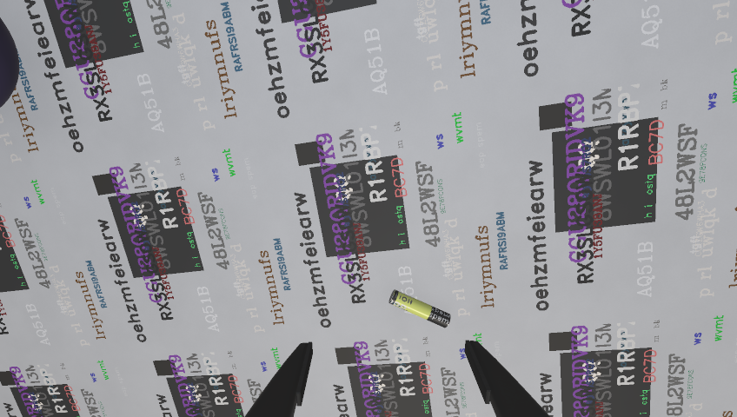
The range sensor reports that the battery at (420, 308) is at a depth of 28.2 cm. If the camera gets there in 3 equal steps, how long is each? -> 9.4 cm.
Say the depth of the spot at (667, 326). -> 27.5 cm.
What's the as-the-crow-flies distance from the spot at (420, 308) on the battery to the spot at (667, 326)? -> 19.5 cm.
